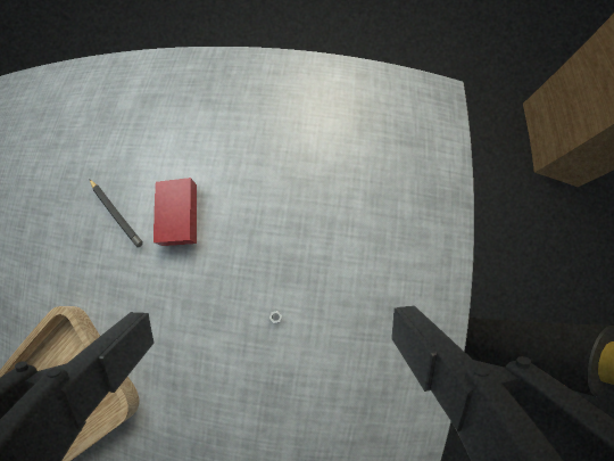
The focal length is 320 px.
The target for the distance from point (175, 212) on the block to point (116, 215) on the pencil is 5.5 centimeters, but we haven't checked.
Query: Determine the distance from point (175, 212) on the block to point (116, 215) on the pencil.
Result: roughly 7 centimeters
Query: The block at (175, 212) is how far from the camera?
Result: I'd say 26.6 centimeters.
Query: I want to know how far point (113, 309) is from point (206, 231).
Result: ~12.1 centimeters
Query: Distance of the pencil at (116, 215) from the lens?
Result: Around 27.5 centimeters.
